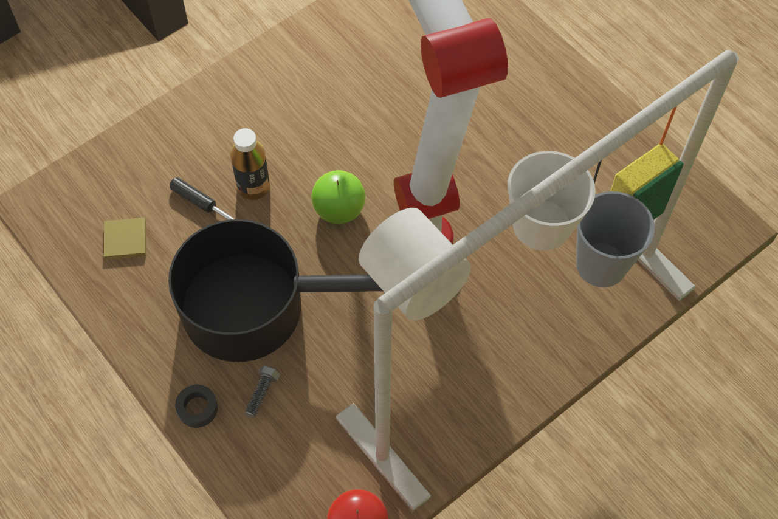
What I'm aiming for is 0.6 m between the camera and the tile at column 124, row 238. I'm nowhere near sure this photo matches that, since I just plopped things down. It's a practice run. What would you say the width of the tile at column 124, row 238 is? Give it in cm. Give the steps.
Depth: about 166.2 cm
Edge pixels: (103, 240), (145, 236)
Size in the image = sqrt((145 - 103)^2 + (240 - 236)^2) = 42 px
Focal length: about 1180 px
Physical size = depth * size in the image / focal length = 166.2 * 42 / 1180 = 5.9 cm
